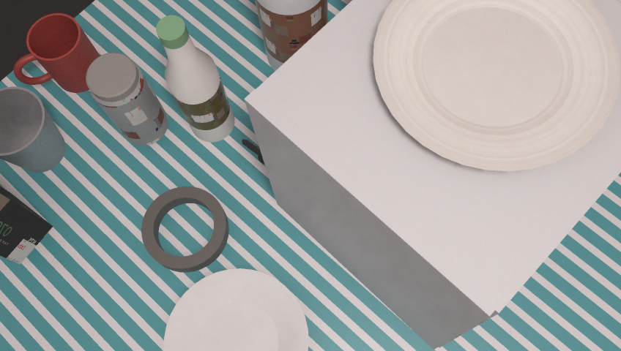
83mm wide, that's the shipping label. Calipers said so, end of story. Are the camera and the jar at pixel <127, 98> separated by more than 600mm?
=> Yep.
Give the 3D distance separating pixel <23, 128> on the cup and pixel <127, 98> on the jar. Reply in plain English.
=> 208mm or so.
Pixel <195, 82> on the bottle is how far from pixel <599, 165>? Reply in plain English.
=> Just about 426mm.
